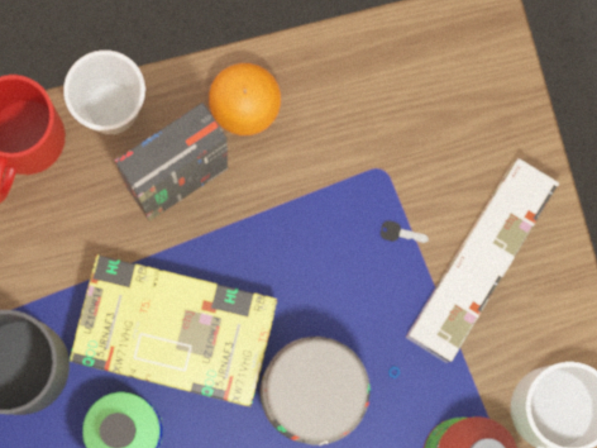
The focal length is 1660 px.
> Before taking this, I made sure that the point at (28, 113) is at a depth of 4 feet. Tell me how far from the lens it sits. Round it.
4 feet
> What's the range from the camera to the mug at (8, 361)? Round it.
4 feet
